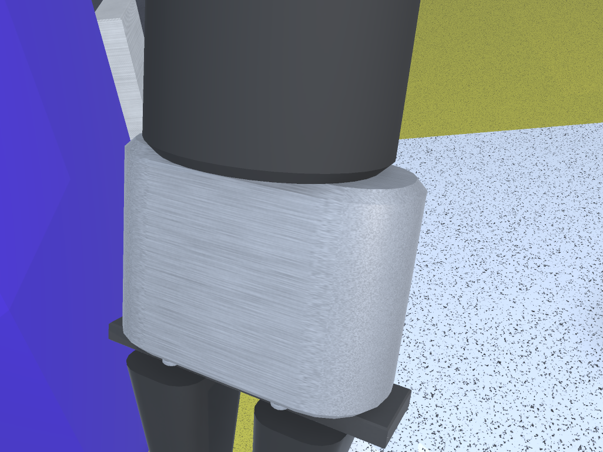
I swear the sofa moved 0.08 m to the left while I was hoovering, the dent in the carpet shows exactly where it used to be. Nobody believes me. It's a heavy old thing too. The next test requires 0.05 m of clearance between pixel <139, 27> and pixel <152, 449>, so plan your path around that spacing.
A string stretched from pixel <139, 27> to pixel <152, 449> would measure 1.54 m.
